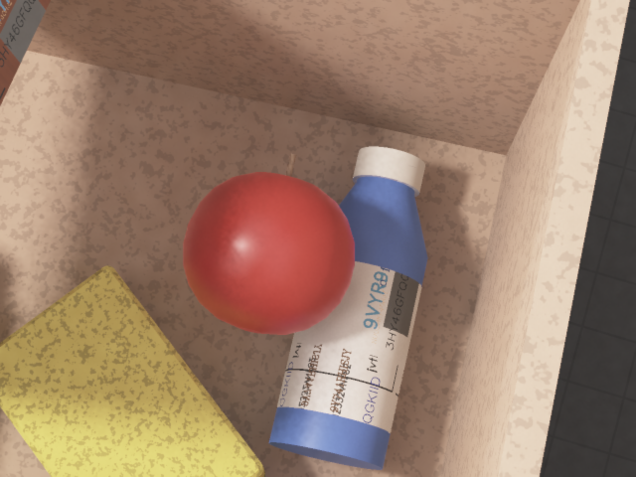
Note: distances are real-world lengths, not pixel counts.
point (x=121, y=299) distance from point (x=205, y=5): 13 cm
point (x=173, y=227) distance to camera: 66 cm
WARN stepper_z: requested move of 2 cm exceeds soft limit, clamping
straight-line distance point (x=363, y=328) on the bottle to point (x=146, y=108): 15.5 cm
